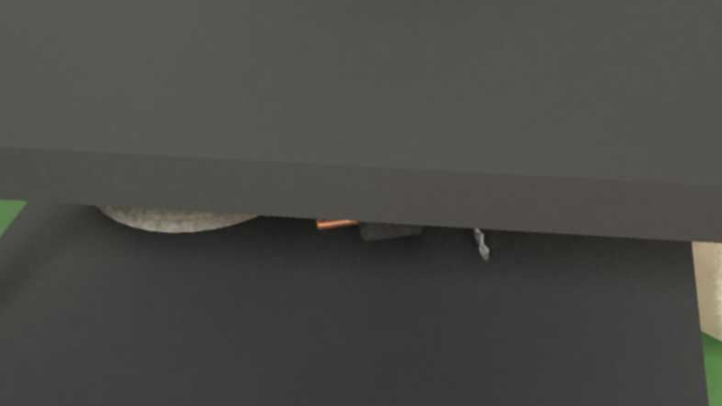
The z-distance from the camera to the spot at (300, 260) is 42cm.
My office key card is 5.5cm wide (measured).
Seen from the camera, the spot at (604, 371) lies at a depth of 35cm.
